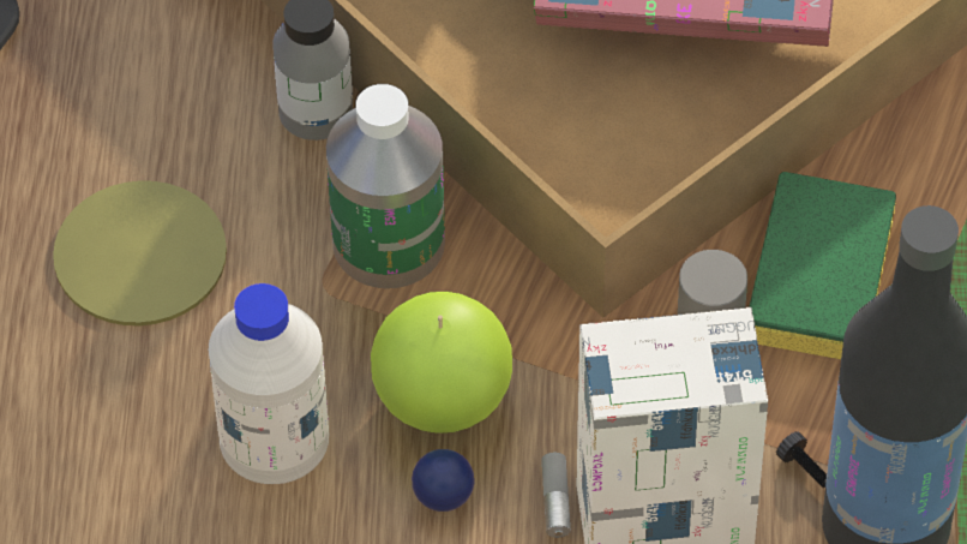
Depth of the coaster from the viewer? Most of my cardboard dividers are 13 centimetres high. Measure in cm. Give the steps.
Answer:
True size: about 10.3 cm
Opposite edges: (54, 252), (226, 252)
Apparent size = 226 - 54 = 172 px
Focal length: about 3940 px
Distance from the camera = focal length * true size / apparent size = 3940 * 10.3 / 172 = 235.9 cm
